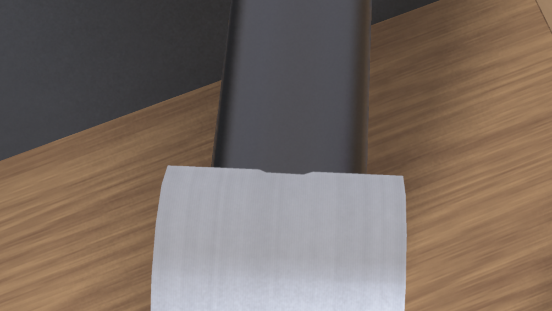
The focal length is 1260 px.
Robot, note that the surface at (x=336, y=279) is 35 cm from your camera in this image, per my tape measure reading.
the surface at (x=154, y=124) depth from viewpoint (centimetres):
115.8
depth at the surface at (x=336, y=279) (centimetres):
35
